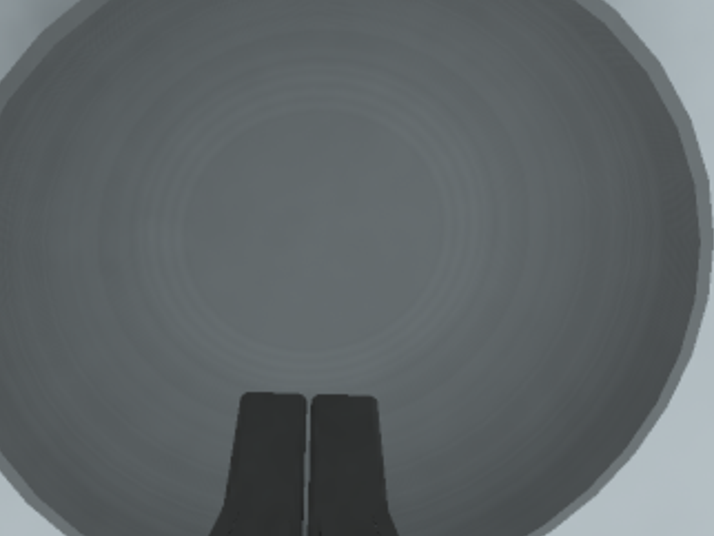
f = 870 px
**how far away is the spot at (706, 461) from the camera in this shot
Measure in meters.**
0.278

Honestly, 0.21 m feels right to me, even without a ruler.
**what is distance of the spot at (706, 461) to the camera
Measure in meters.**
0.278

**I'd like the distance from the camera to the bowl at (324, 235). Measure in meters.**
0.221

